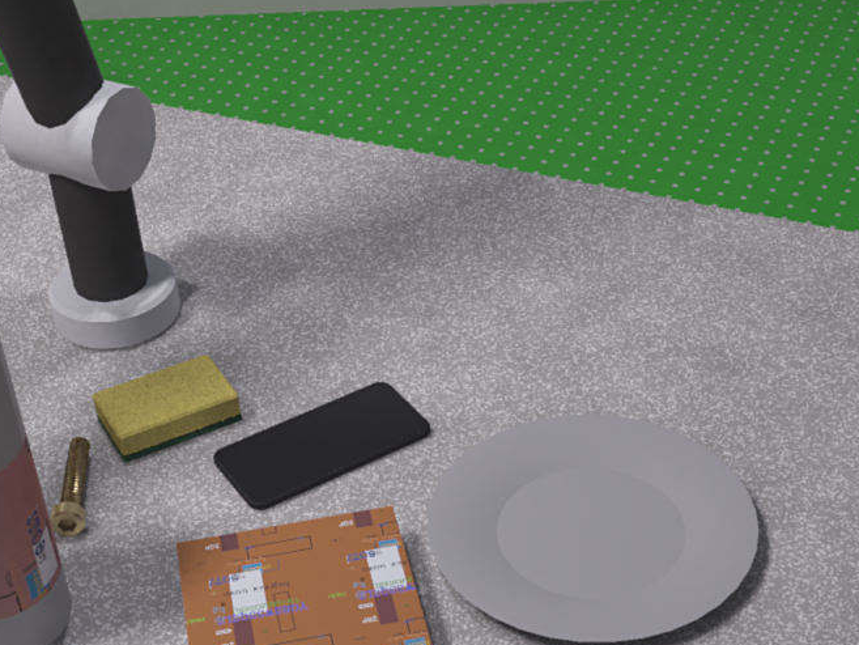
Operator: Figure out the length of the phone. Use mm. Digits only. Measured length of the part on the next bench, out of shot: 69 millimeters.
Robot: 156
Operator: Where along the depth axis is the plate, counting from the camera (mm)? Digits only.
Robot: 1118
